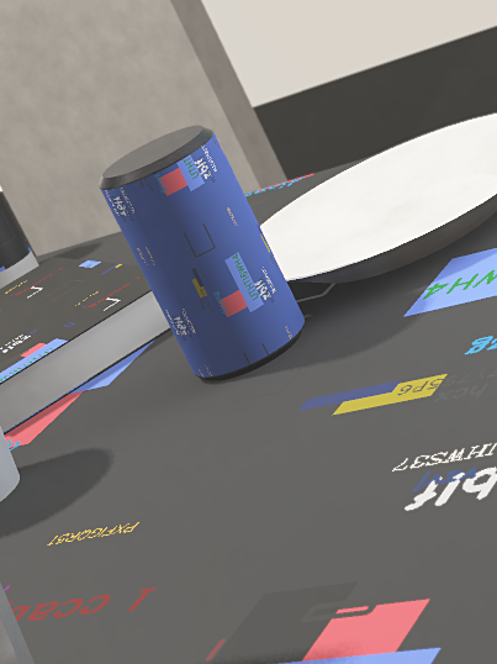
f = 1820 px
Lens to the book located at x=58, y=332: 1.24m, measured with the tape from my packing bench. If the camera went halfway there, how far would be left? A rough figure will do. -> That comes to 0.62m.
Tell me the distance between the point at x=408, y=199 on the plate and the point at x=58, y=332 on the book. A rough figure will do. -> It comes to 0.26m.
